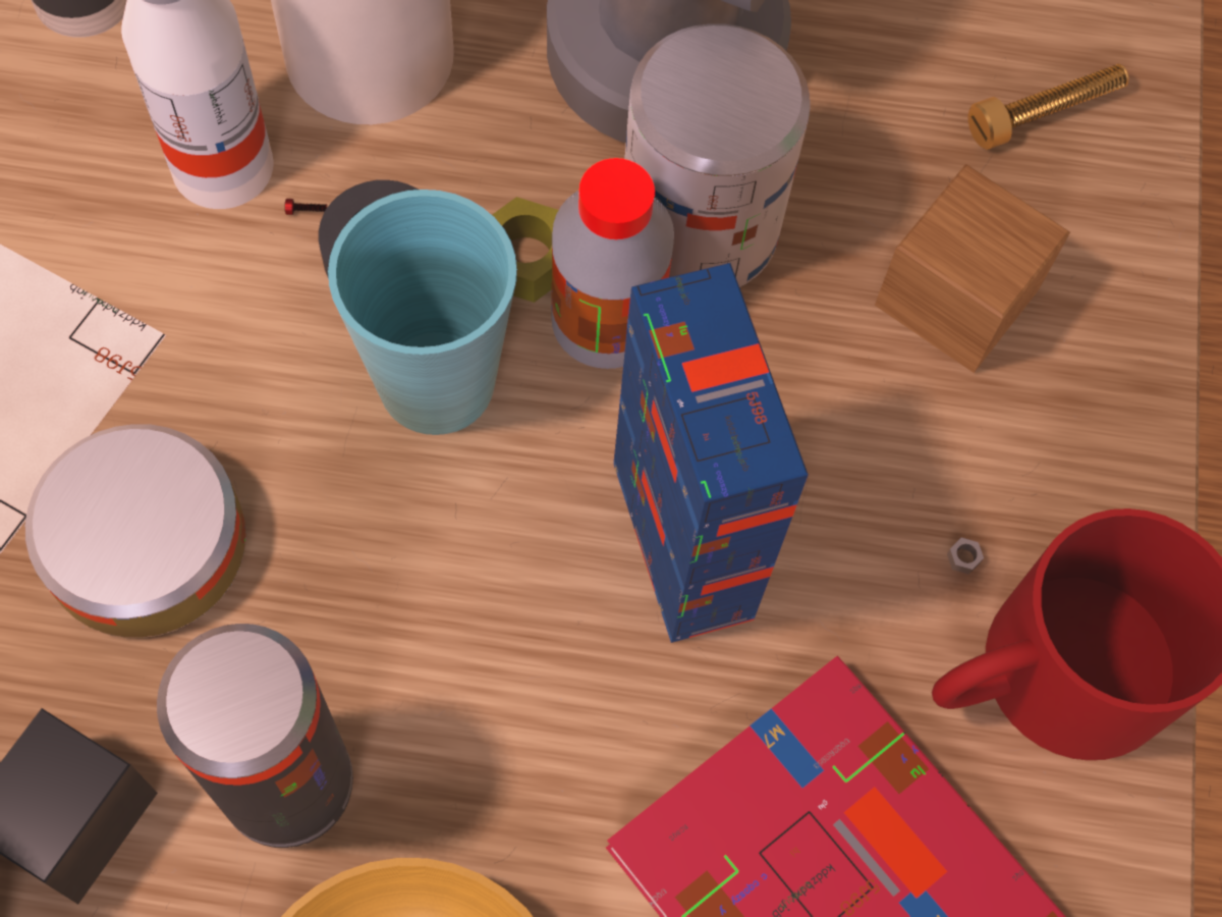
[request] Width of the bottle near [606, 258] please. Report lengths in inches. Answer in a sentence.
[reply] For the bottle near [606, 258], the width is 1.9 in.
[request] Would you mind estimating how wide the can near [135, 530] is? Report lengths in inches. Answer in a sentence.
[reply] The span of the can near [135, 530] from edge to edge is 3.3 in.
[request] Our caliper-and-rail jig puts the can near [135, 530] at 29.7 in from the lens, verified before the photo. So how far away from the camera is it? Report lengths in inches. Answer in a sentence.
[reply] The can near [135, 530] has a depth from the camera of 29.7 in.
